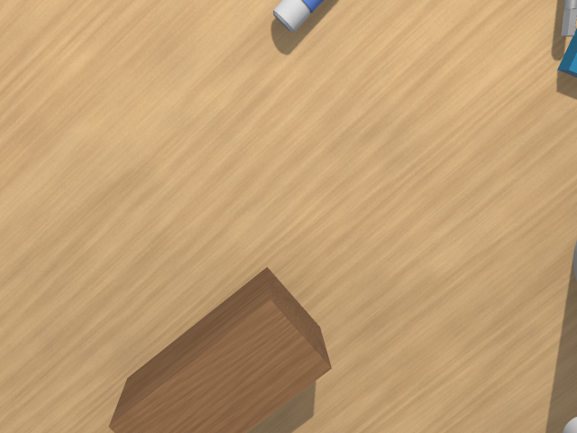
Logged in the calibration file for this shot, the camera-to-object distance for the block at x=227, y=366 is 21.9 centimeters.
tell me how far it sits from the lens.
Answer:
21.9 centimeters
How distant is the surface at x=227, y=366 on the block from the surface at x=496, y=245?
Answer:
12.4 centimeters
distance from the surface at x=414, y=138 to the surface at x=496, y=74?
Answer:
4 centimeters
